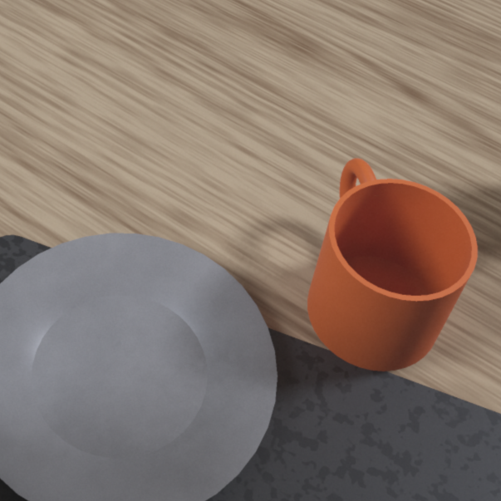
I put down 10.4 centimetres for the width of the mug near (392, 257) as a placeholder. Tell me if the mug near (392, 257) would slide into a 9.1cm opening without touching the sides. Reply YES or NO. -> YES
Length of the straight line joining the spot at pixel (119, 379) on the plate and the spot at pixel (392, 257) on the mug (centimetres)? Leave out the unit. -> 18.9
